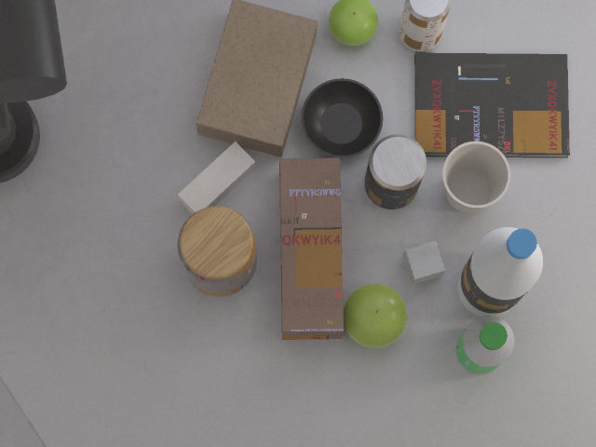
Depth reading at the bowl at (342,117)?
2.2m
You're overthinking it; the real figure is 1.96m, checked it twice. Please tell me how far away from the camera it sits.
1.96m
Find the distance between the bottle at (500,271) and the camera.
1.73m
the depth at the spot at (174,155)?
1.95m
